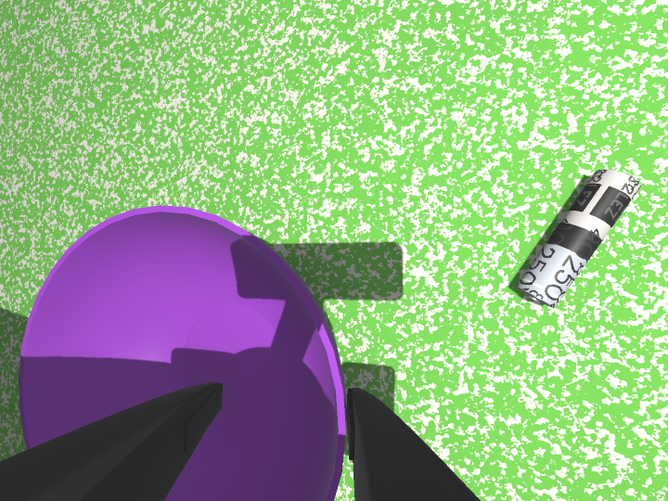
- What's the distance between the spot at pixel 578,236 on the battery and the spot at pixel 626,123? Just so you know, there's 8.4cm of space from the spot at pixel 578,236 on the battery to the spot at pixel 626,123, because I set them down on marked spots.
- 8.4cm
